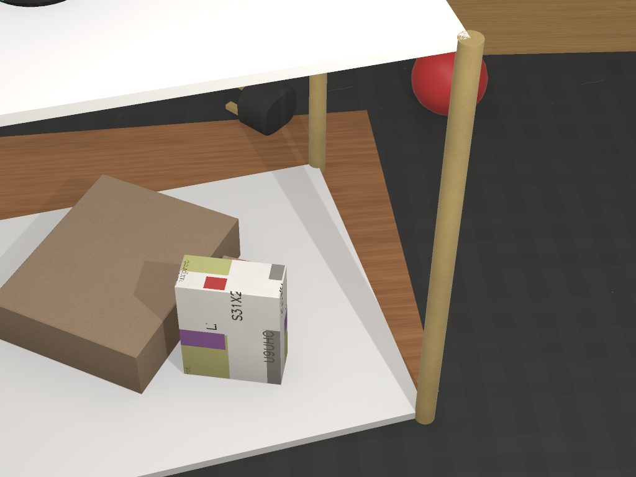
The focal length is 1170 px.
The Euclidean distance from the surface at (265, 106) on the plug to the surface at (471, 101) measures 36.8 centimeters.
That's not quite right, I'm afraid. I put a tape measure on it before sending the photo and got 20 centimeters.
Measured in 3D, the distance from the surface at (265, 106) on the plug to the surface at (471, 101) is 20 centimeters.
